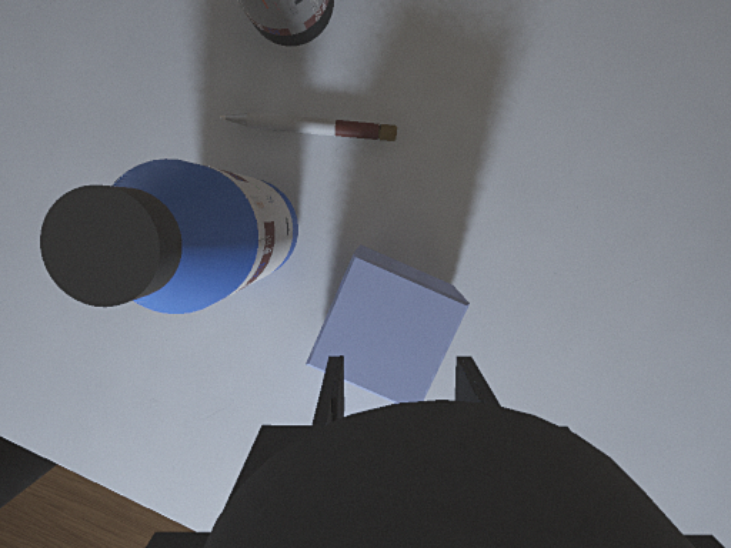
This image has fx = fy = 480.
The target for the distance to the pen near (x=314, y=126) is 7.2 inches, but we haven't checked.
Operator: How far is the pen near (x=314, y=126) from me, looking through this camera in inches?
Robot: Estimated at 9.1 inches.
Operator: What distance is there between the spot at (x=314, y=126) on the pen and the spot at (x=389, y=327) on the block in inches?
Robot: 4.1 inches or so.
